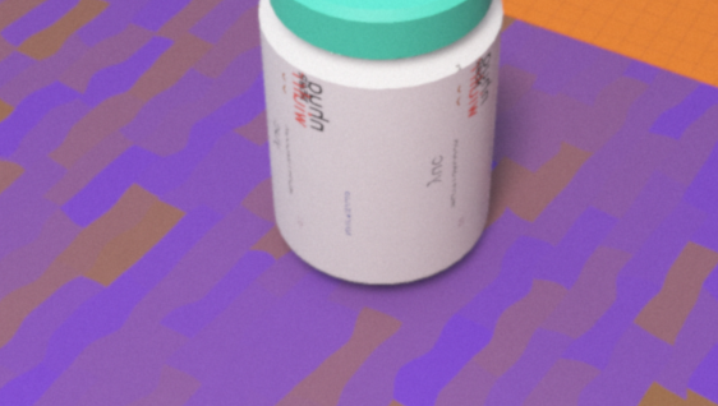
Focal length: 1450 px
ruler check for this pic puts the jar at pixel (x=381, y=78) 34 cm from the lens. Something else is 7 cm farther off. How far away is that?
41 cm.
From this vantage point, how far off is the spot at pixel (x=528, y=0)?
48.3 cm.
